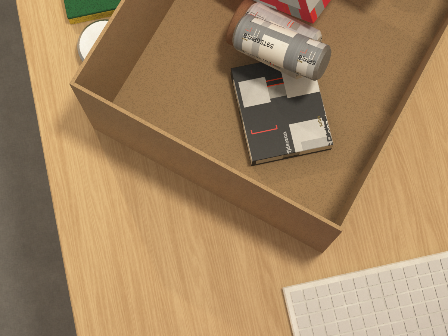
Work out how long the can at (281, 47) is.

140 mm.

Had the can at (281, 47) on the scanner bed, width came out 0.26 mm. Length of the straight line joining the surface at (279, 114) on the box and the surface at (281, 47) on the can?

142 mm.

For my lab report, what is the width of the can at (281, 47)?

It looks closer to 52 mm, so I'd double-check that 0.26 mm.

